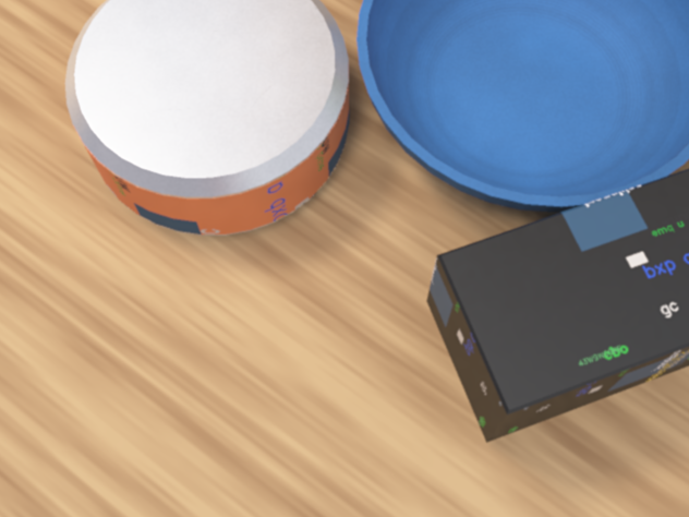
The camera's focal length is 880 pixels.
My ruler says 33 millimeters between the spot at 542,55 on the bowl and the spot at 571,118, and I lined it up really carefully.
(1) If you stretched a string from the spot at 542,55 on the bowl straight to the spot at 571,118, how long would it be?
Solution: 33 millimeters.
